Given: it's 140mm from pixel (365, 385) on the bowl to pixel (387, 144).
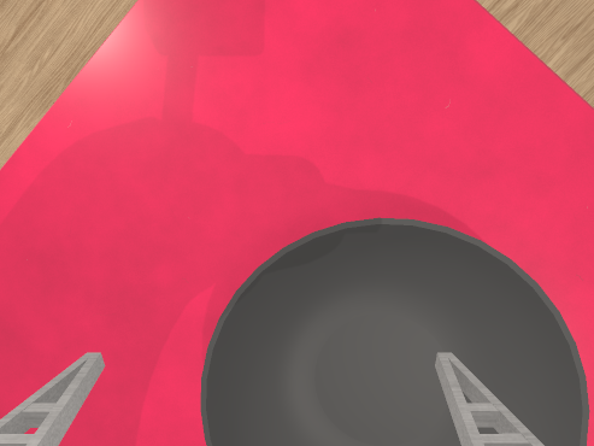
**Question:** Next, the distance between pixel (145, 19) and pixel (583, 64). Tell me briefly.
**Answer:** 1127mm

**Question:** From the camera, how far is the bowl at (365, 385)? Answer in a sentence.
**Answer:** That's 241mm.

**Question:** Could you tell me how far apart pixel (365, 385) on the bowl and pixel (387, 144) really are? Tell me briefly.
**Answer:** According to the information above, 140mm.

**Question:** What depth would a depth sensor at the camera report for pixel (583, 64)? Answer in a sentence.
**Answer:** It's 1024mm away.

